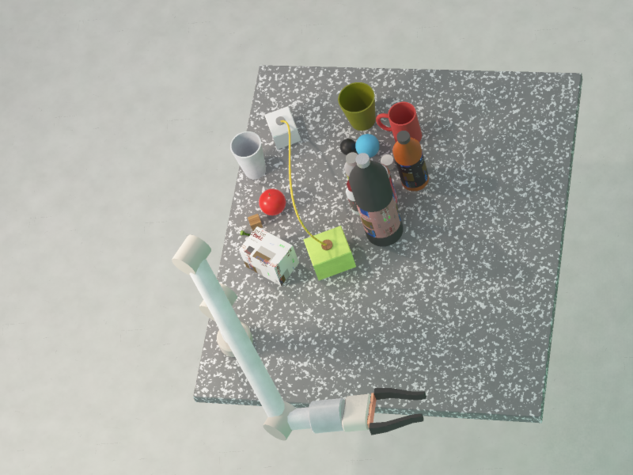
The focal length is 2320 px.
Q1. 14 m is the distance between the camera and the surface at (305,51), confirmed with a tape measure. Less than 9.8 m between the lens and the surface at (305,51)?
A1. nope

